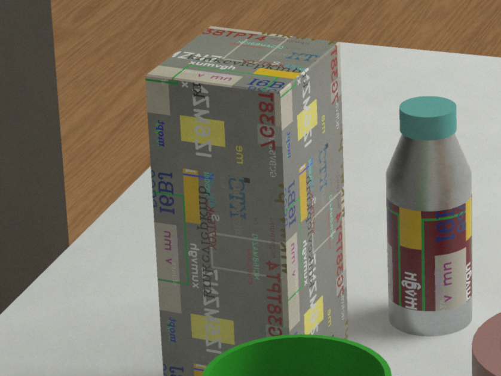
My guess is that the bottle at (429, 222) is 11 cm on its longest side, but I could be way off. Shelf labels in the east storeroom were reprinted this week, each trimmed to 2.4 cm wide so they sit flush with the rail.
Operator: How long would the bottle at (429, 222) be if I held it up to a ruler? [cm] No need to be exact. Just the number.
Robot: 13
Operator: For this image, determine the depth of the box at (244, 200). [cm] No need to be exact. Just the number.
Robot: 122
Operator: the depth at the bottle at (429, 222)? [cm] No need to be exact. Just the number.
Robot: 135
